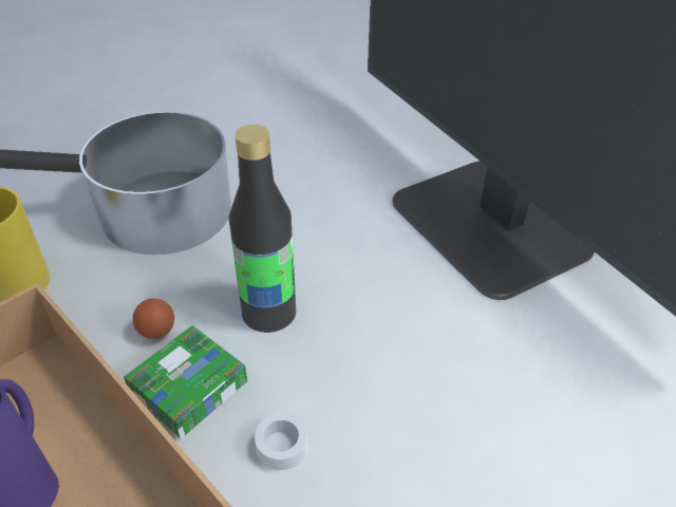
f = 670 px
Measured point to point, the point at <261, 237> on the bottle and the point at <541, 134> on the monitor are 12.3in apart.
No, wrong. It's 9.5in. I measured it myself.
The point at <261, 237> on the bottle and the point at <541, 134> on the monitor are 9.5in apart.
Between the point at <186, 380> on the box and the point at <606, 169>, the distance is 13.6in.
